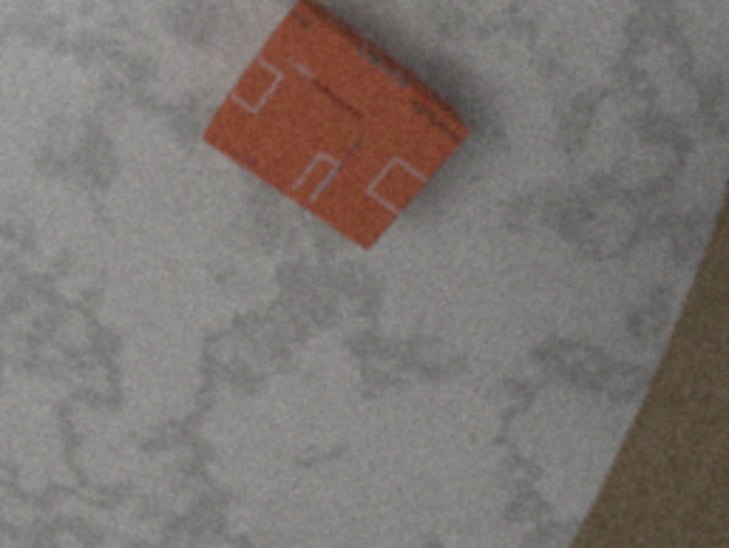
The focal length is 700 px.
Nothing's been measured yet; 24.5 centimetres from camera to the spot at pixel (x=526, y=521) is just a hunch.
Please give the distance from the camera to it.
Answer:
About 32.7 centimetres.
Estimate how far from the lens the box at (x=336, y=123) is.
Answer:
About 19.5 centimetres.
